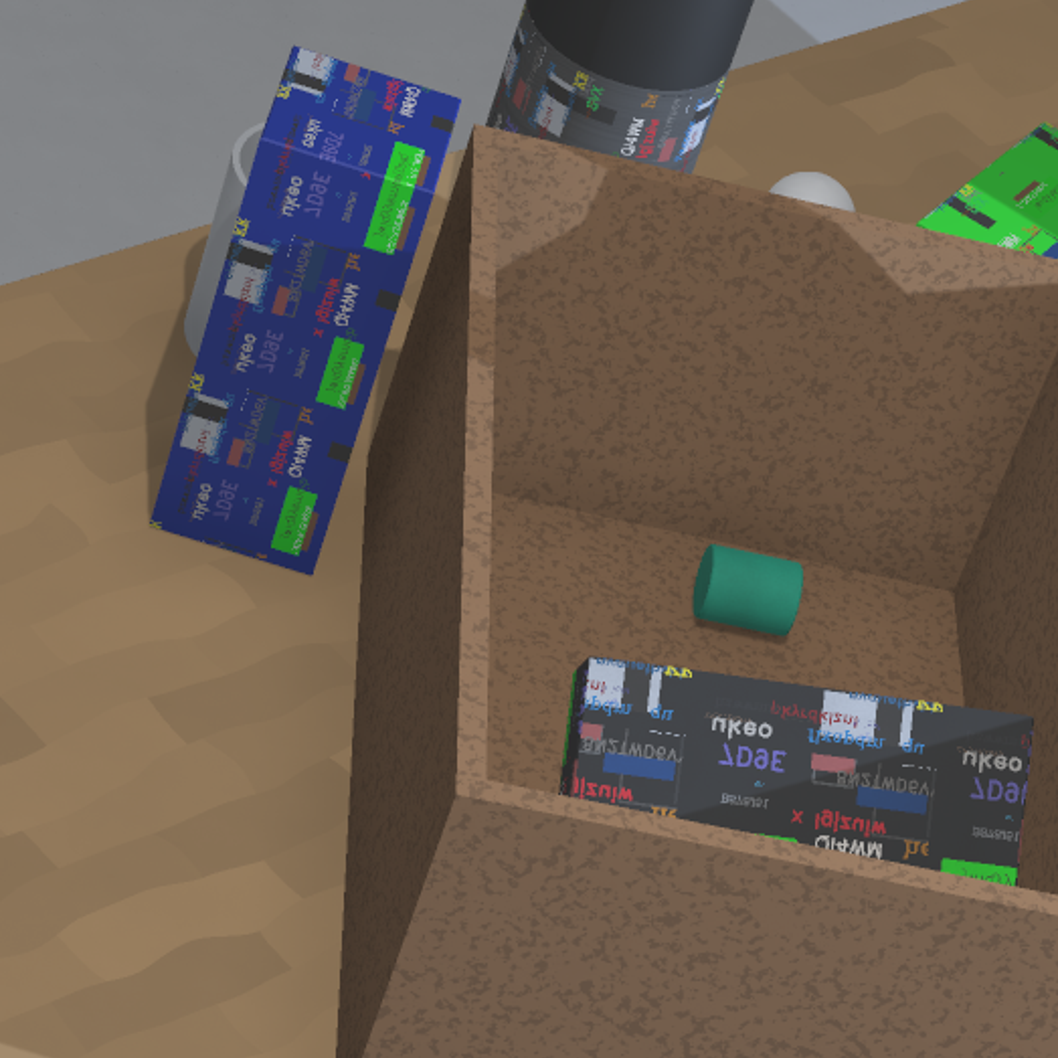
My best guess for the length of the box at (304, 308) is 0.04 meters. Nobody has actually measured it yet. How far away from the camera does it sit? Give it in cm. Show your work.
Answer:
Actual span ≈ 20.1 cm
Opposite edges: (227, 548), (376, 73)
Apparent span = √((376 − 227)² + (548 − 73)²) = 498 px
Focal length ≈ 4680 px
Distance = focal length × actual span / apparent span = 4680 × 20.1 / 498 = 188.9 cm
